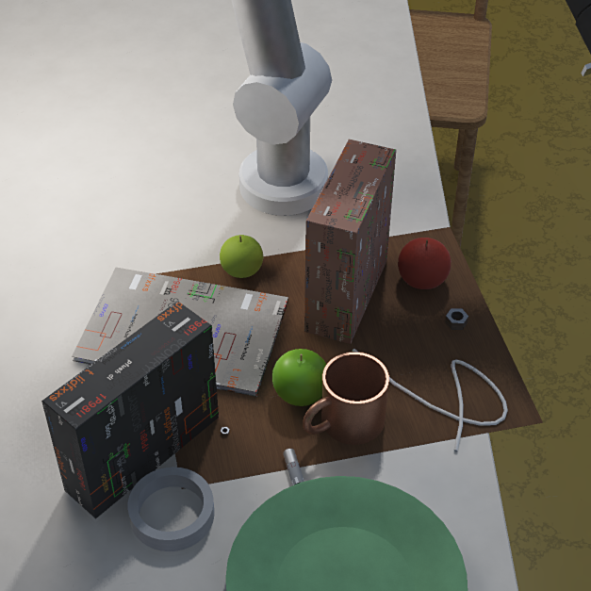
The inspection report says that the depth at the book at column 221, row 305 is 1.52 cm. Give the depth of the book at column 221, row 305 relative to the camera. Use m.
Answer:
That 1.52 cm doesn't fit this picture. I'd estimate 1.52 m.
